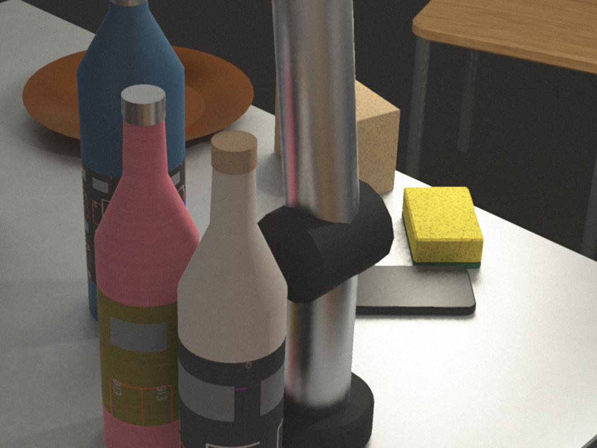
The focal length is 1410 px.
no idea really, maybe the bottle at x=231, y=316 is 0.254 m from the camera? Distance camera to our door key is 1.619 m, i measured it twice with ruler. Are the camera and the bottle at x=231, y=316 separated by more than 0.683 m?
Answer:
Yes.
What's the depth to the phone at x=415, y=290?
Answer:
1.297 m.
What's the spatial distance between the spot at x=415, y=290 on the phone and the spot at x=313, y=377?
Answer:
0.248 m.
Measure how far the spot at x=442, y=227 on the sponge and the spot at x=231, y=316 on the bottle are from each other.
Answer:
0.449 m.
